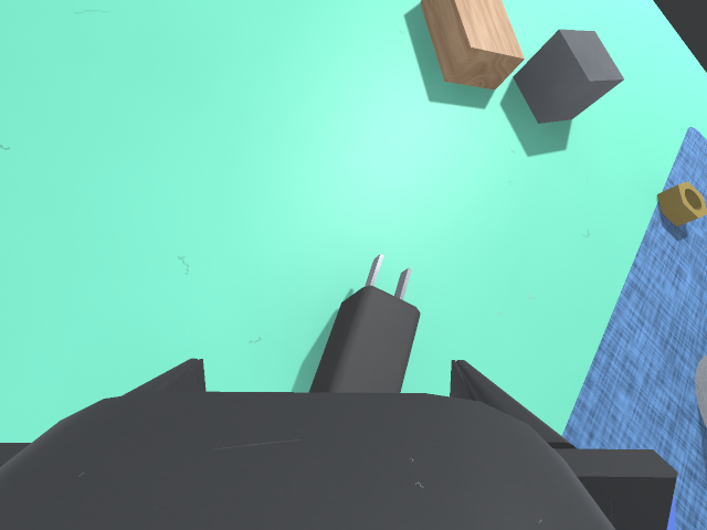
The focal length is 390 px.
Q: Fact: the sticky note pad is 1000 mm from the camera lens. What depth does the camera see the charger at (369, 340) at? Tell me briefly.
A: Looks like 124 mm.
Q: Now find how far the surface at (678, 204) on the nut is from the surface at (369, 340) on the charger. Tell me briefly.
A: Estimated: 257 mm.
